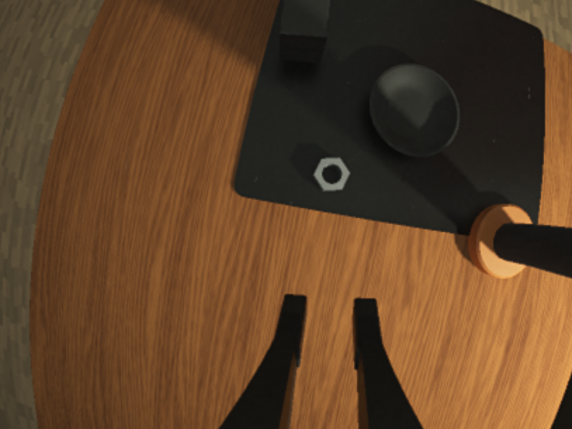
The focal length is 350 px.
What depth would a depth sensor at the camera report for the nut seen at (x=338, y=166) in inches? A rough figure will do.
14 in
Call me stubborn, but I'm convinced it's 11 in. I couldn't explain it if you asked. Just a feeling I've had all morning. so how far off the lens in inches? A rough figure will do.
14 in
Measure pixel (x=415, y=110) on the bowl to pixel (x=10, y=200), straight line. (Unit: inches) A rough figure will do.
66 in
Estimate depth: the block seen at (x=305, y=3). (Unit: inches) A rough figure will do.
12 in
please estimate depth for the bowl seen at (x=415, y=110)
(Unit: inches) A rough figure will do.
14 in
